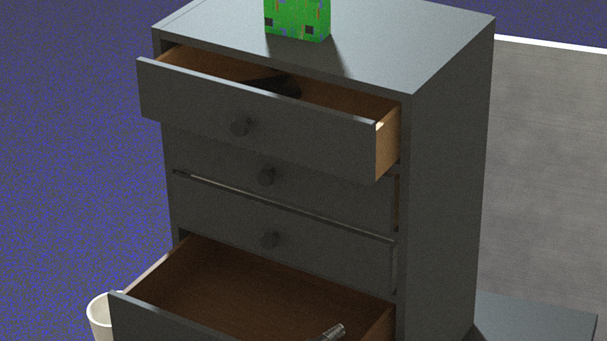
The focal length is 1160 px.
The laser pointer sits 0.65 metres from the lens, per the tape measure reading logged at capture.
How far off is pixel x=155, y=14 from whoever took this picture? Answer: 5.34 metres.
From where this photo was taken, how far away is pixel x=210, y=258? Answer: 1.97 metres.
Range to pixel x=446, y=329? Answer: 1.9 metres.
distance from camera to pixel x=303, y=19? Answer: 1.64 metres.
